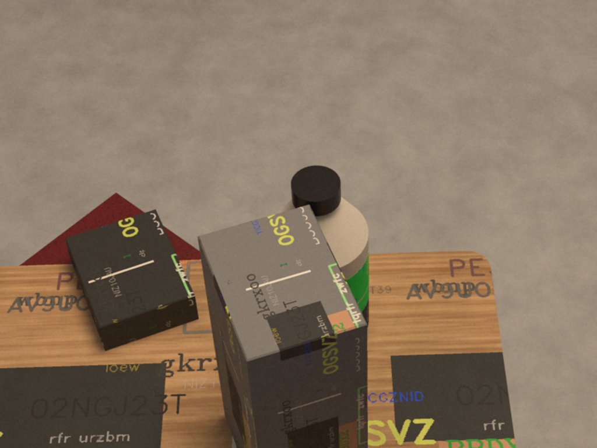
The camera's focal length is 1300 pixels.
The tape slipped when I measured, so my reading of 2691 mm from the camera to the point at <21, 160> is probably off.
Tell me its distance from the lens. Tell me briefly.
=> Depth: 2033 mm.
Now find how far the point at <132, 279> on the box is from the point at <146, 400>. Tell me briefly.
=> 86 mm
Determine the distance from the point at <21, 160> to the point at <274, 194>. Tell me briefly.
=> Estimated: 408 mm.
